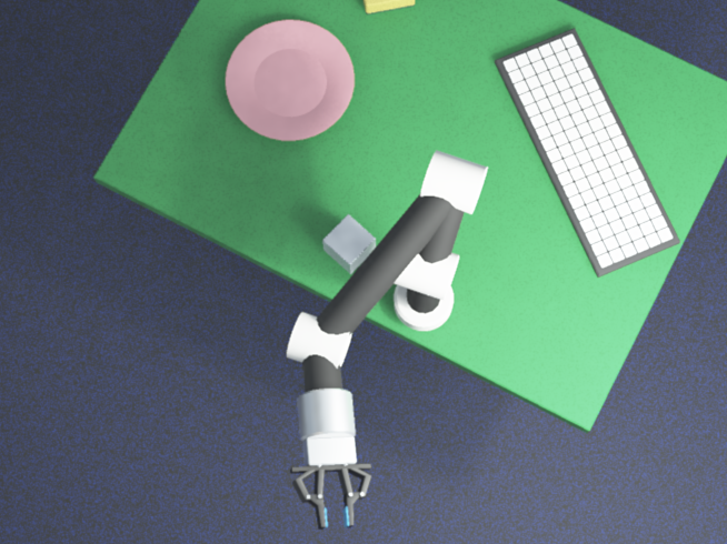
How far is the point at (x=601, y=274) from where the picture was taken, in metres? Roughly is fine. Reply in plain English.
Its depth is about 2.3 metres.

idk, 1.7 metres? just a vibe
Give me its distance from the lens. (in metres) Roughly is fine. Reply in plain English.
Depth: 2.3 metres.

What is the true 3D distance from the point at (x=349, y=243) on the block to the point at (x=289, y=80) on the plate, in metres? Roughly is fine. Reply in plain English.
0.3 metres or so.

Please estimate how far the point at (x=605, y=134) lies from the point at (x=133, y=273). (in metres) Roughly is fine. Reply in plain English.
About 1.1 metres apart.

